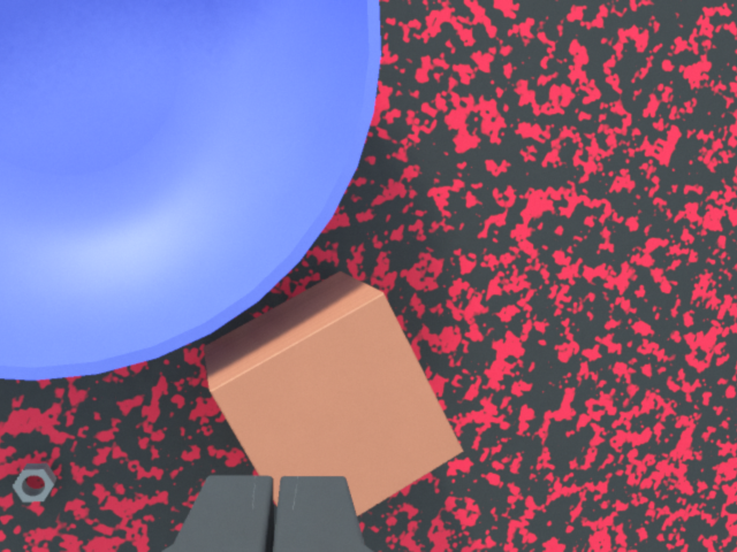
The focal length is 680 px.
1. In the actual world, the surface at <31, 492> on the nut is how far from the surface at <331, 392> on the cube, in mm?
roughly 99 millimeters
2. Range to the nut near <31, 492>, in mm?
The camera is 195 millimeters from the nut near <31, 492>.
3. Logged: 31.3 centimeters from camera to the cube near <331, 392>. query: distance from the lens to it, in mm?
The stated value is 313 millimeters.
